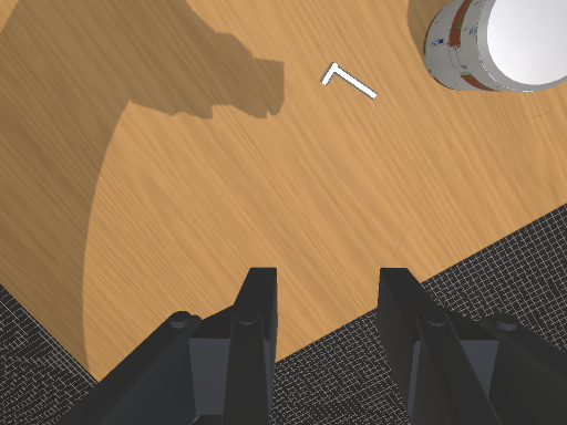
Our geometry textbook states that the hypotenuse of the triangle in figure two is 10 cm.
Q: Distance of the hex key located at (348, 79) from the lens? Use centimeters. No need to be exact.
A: 33 cm
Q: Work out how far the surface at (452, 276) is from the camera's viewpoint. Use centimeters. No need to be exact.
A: 131 cm
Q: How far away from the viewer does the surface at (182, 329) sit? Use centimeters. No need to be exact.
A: 8 cm
